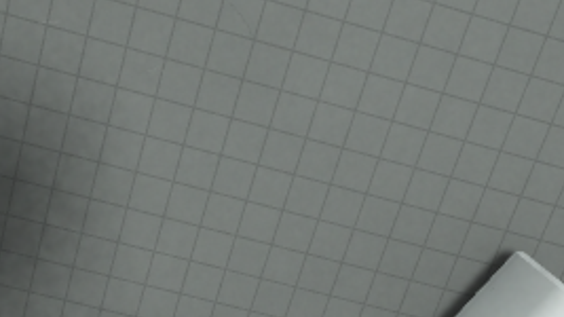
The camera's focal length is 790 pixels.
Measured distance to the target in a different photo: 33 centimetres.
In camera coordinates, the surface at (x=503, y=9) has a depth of 18 centimetres.
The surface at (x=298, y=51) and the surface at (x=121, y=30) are 4 centimetres apart.
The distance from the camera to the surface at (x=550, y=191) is 19 centimetres.
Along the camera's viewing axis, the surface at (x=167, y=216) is 18 centimetres out.
